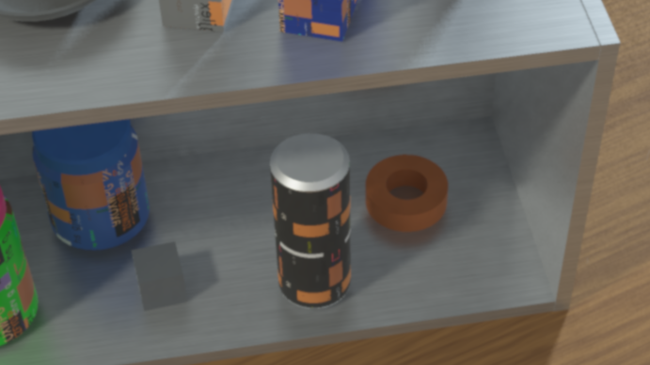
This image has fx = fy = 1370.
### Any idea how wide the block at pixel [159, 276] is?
0.032 metres

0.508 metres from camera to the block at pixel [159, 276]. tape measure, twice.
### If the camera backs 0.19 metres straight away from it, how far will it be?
0.698 metres

